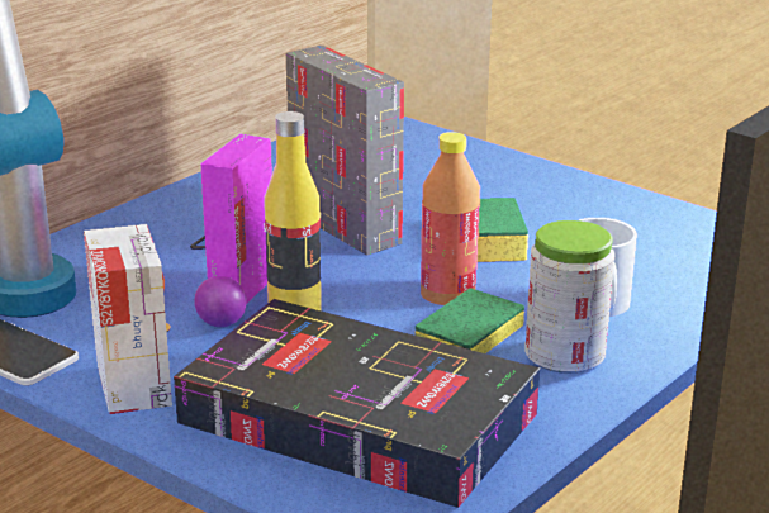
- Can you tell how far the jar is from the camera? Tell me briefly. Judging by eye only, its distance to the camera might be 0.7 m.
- Roughly 1.6 m from the viewpoint.
